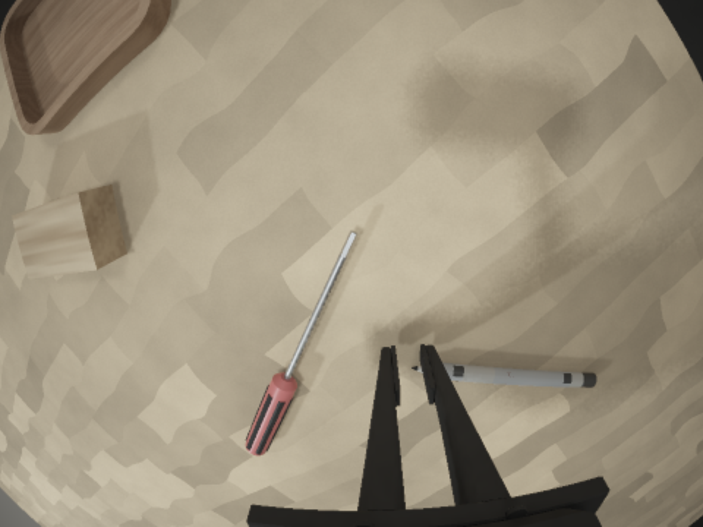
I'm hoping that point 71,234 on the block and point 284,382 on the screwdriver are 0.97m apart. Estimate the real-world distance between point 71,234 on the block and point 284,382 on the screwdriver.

0.115m.

